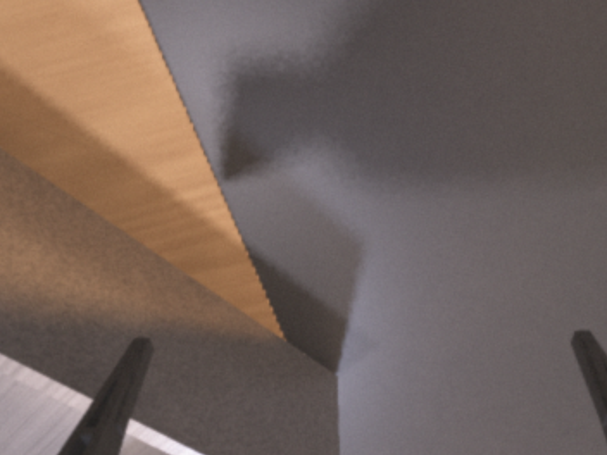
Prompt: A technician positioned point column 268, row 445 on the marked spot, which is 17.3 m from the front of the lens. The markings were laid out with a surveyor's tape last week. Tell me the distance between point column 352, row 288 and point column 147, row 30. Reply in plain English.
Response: It comes to 10.7 cm.

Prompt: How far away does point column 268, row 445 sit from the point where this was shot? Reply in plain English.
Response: About 17.3 cm, going by the photo. Is 17.3 m a typo?

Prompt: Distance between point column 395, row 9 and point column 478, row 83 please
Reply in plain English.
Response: approx 3.3 cm

